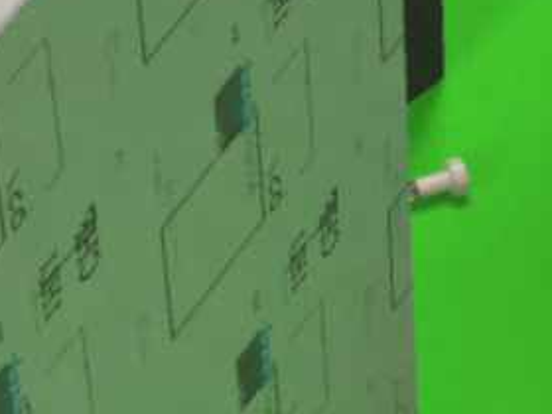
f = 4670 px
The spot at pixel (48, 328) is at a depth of 87.2 cm.
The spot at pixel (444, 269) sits 115 cm from the camera.
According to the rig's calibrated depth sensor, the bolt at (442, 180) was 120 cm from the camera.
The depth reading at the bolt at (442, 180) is 120 cm.
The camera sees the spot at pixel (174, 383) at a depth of 97.2 cm.
